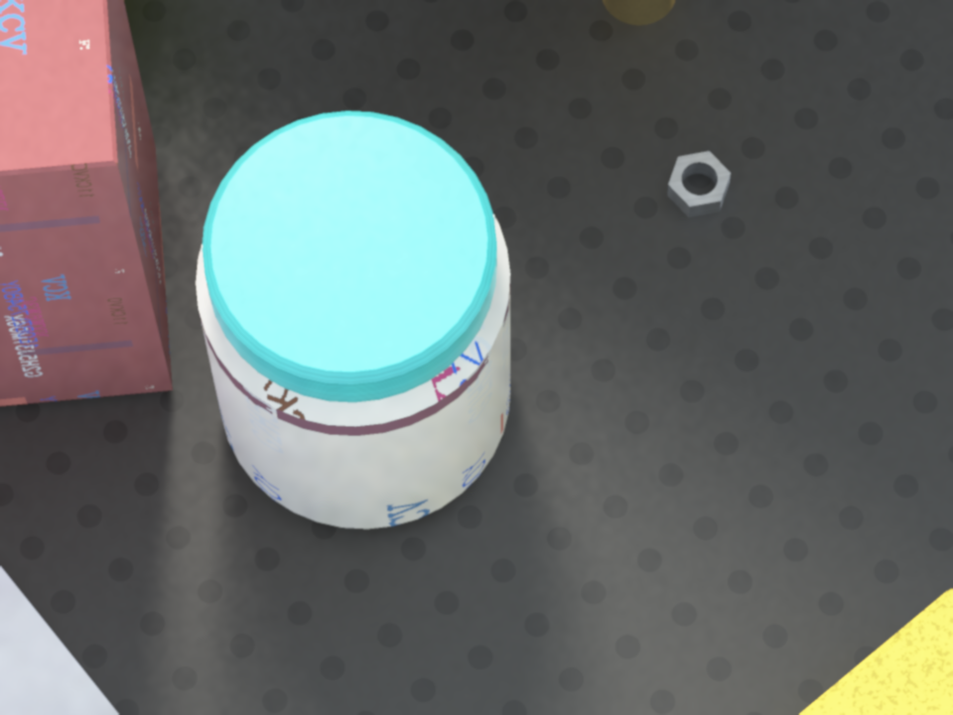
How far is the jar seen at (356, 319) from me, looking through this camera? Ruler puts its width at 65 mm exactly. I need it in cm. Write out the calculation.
True span ≈ 6.5 cm (given)
Edges: (202, 319), (509, 319)
Apparent span = 509 - 202 = 307 px
Focal length ≈ 3790 px
Depth = focal length · true span / apparent span = 3790 · 6.5 / 307 = 80.2 cm
